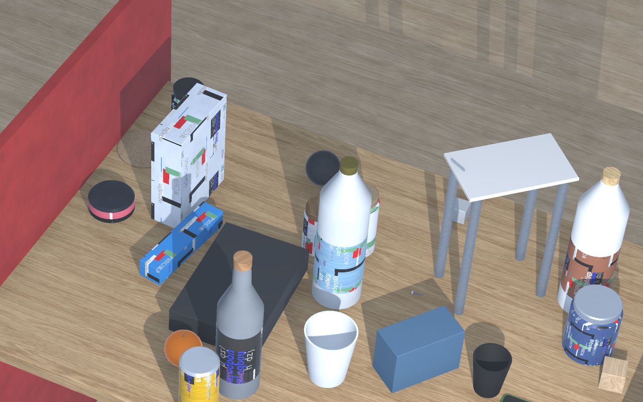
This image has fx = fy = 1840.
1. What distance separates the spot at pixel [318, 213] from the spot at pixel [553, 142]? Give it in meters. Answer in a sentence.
The distance is about 0.43m.
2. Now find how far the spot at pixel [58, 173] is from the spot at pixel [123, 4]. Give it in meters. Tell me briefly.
About 0.33m, straight-line.
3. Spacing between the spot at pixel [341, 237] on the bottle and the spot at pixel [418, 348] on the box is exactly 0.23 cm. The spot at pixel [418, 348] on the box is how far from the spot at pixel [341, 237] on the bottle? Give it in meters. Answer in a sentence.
About 0.23m, going by the photo. Is 0.23 cm a typo?
